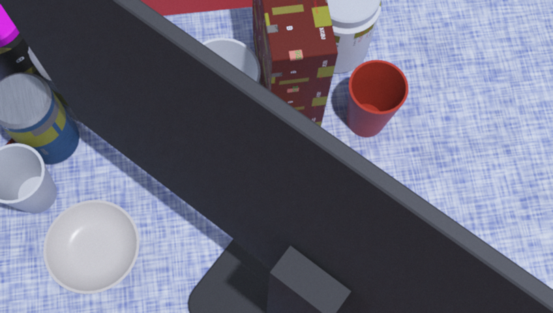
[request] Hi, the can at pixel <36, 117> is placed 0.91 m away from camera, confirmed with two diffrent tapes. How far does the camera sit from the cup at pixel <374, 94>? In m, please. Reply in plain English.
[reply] 1.071 m.
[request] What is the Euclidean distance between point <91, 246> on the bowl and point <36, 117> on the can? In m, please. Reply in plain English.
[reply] 0.223 m
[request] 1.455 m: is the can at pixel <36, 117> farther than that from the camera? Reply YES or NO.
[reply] NO.
